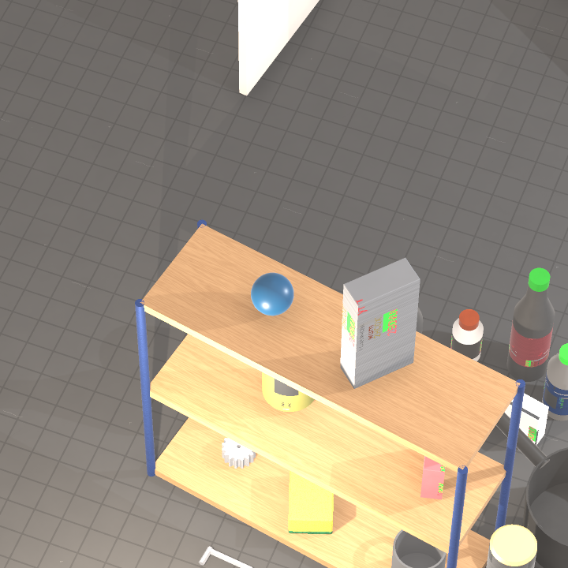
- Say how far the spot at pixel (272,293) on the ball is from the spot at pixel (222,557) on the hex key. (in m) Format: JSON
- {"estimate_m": 0.5}
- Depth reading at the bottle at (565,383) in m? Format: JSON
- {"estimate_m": 3.89}
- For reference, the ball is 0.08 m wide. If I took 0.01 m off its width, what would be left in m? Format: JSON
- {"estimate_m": 0.07}
